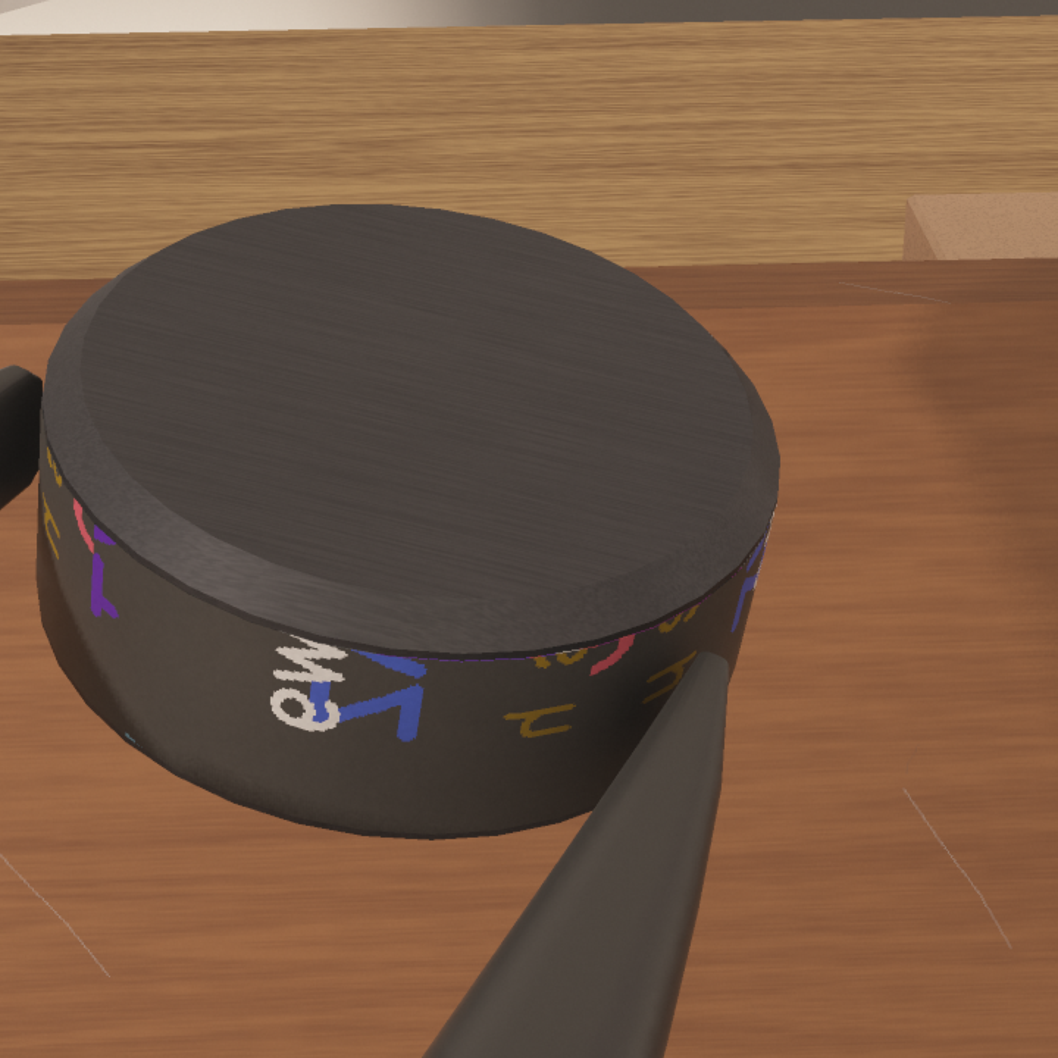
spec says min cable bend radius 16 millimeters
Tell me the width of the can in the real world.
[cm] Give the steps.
Distance ≈ 28.1 cm
Endpoints: (38, 497), (765, 546)
Size in the image = √((765 - 38)² + (546 - 497)²) = 729 px
Focal length ≈ 2540 px
Real size = distance × size in the image / focal length = 28.1 × 729 / 2540 = 8.1 cm
